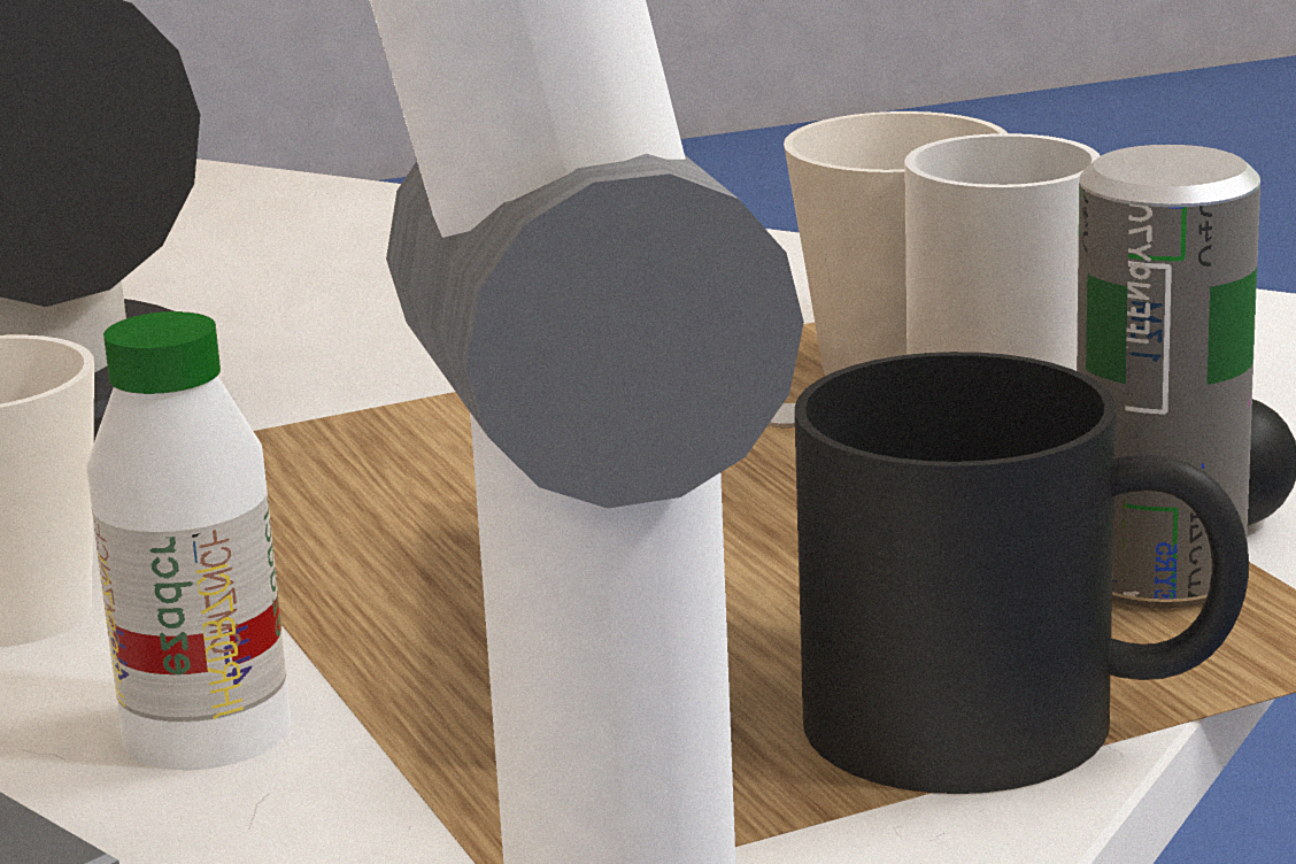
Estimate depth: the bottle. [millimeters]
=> around 748 millimeters
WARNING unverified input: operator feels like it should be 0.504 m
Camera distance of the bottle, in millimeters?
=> around 748 millimeters
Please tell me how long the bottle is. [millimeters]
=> around 128 millimeters
